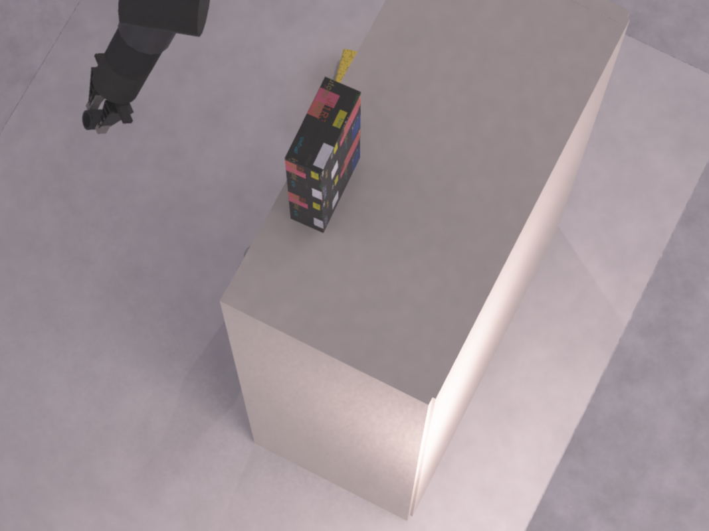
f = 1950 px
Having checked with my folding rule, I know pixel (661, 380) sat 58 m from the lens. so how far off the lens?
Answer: Roughly 3.45 m. The 58 m figure must have the wrong number or unit.
